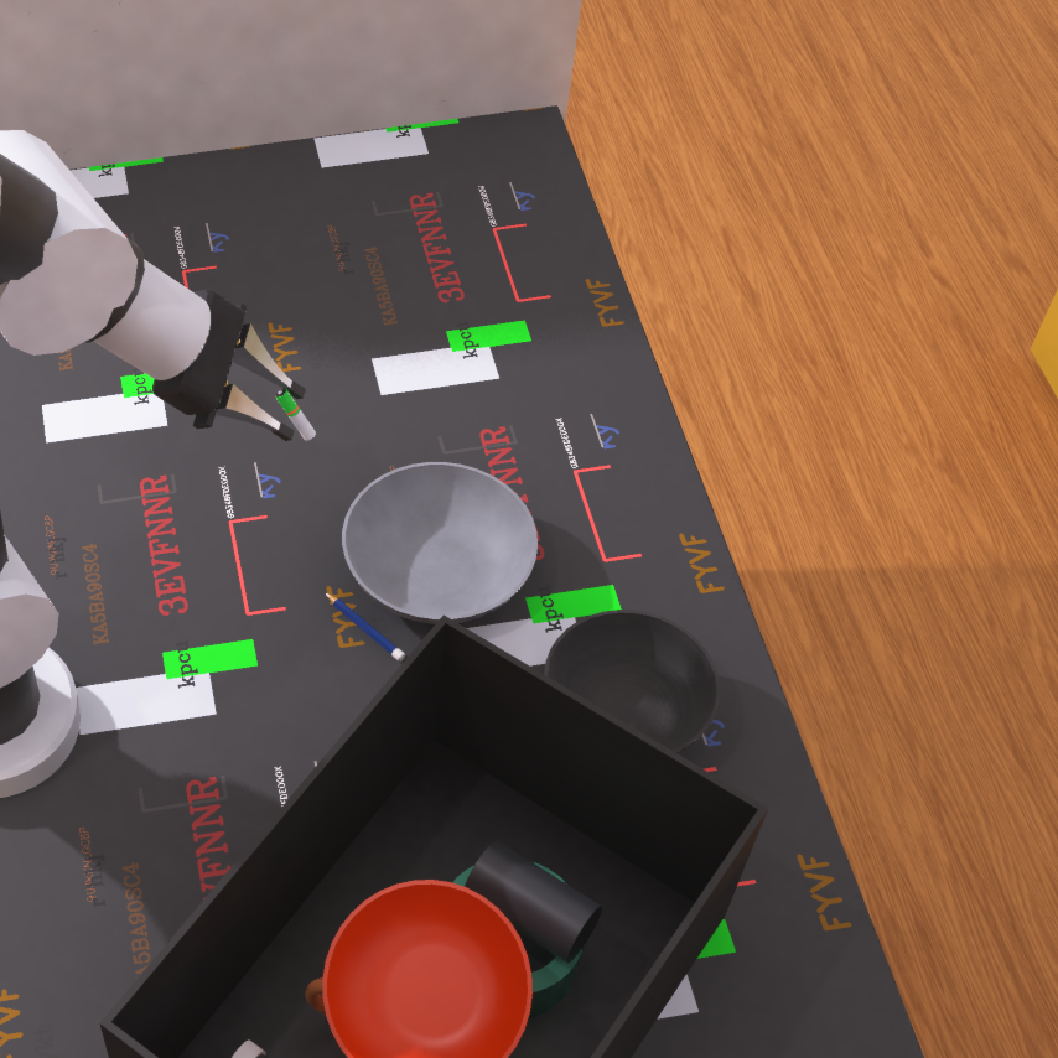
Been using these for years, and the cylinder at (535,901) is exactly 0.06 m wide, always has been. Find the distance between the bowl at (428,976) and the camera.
1.67 m
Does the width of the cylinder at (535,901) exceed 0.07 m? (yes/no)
no
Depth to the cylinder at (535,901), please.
1.71 m
